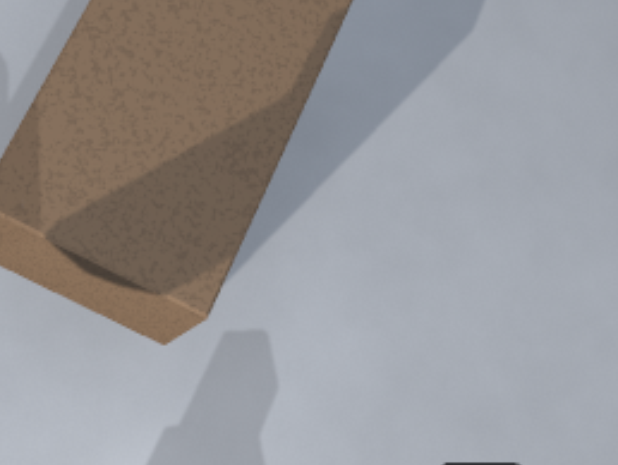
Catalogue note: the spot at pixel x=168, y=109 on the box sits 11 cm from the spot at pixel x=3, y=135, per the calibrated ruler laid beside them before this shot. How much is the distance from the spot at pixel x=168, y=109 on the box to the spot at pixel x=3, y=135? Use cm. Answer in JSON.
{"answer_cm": 11}
